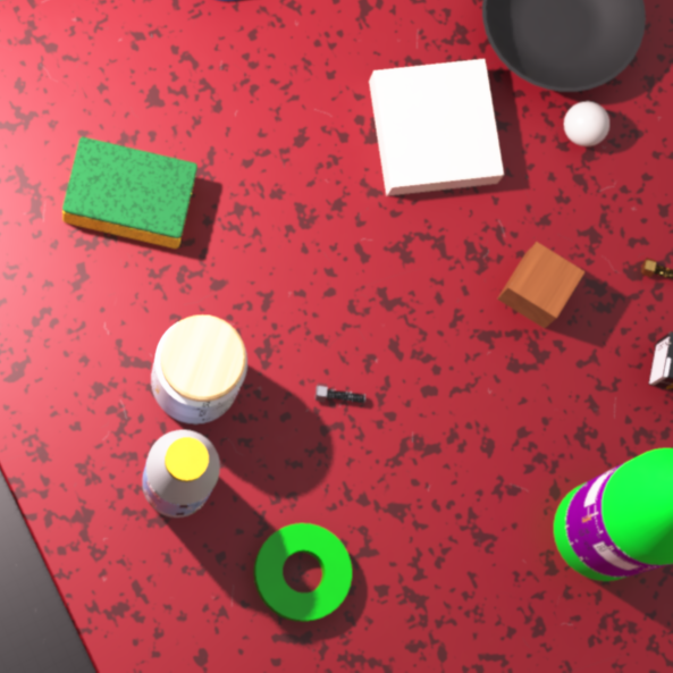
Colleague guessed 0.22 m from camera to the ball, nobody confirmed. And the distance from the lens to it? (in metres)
1.66 m
